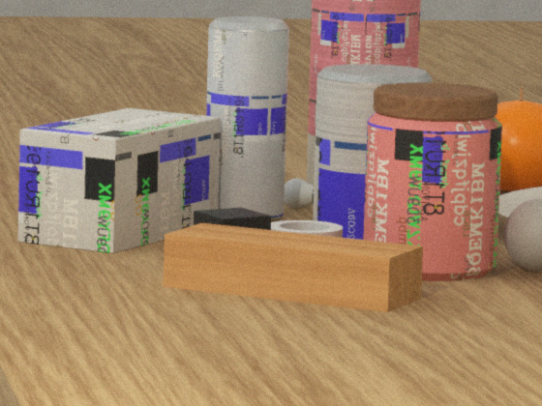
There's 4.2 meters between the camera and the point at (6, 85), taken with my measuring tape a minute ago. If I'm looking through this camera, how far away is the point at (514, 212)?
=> The depth is 3.03 meters.
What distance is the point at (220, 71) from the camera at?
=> It's 3.22 meters away.
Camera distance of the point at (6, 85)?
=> You said it's 4.2 meters.
